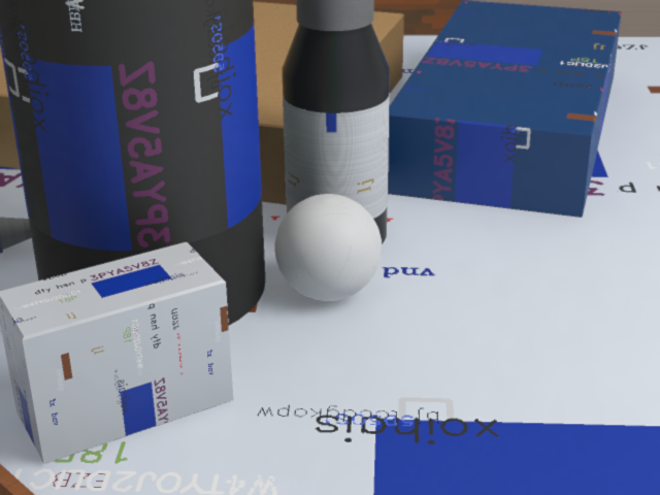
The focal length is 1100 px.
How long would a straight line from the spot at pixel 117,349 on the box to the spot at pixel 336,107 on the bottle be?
13.9 centimetres
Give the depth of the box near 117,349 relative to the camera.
33.7 centimetres
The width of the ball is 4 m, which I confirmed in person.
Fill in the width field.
That 4 m doesn't fit this picture. I'd estimate 4 centimetres.
